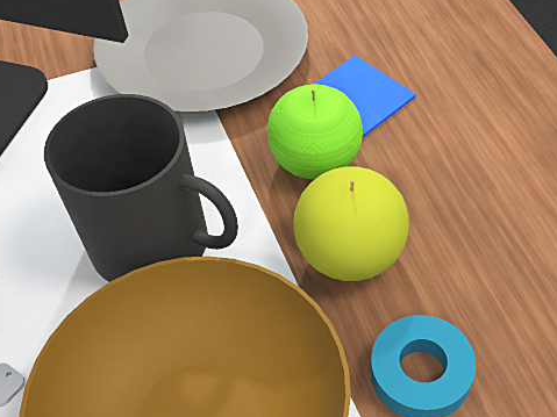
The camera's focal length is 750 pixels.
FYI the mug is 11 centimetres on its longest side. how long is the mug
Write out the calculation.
Actual size ≈ 11.0 cm (as stated)
No estimate is needed, so the answer is 11.0 cm.
